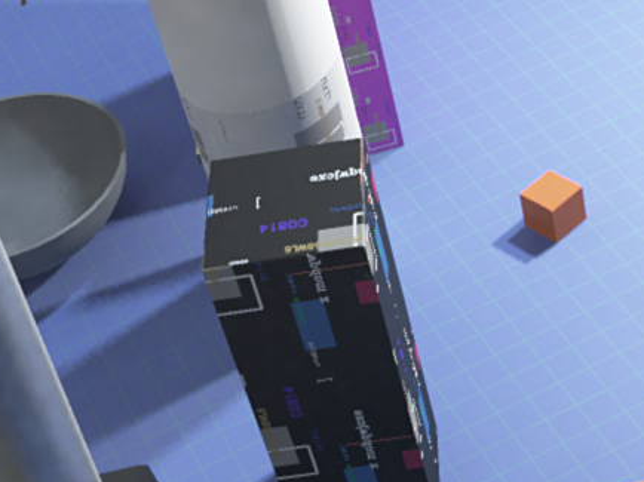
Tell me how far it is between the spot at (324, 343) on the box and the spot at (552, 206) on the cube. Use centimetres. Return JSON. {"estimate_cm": 26}
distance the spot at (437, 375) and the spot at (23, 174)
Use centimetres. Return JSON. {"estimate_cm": 33.9}
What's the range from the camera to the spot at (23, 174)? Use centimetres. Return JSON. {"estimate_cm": 113.9}
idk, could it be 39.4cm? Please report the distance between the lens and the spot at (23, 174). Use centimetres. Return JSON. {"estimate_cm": 113.9}
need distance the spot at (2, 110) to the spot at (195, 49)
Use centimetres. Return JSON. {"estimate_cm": 29.6}
